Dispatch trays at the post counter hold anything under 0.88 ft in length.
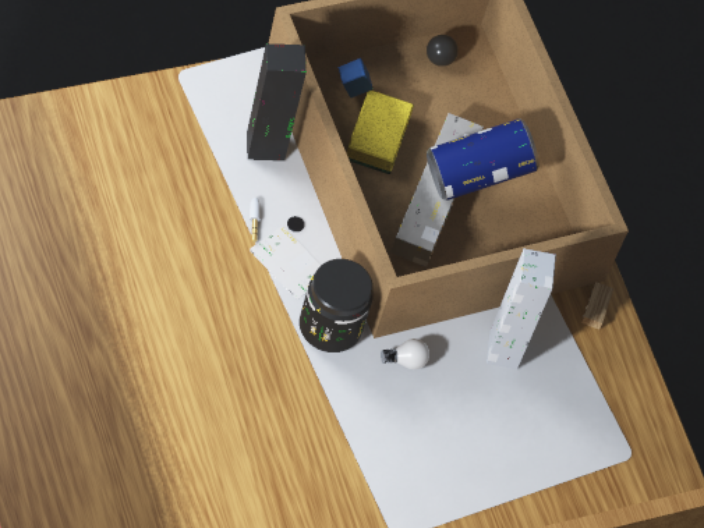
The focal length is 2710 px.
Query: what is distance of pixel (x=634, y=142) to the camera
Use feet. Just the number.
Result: 14.3
